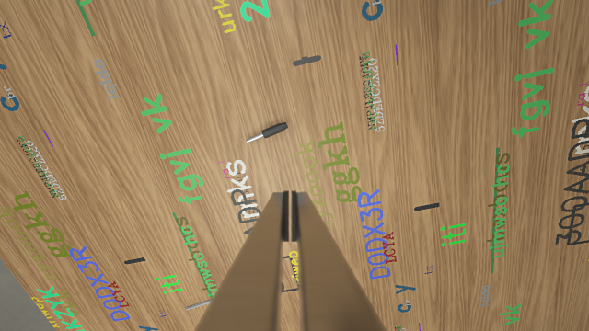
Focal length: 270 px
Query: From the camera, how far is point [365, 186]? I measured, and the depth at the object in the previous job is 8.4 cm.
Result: Somewhere near 28.1 cm.
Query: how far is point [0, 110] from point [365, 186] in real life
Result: About 36.2 cm, straight-line.
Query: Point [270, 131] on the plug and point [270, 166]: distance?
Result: Just about 4 cm.
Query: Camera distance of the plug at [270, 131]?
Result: The depth is 25.3 cm.
